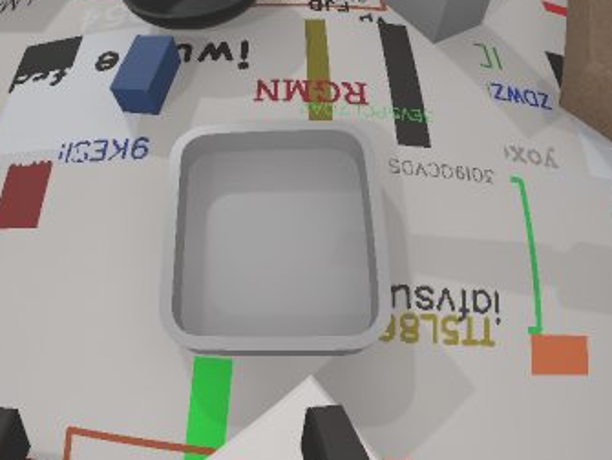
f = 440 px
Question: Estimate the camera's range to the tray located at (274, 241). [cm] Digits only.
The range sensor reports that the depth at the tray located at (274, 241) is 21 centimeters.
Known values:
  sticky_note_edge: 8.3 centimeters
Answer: 21

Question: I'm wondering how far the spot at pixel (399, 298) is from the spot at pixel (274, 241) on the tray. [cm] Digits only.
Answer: 6.5

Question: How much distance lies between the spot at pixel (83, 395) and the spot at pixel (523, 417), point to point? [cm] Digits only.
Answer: 21.6

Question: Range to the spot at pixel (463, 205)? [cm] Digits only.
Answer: 22.6

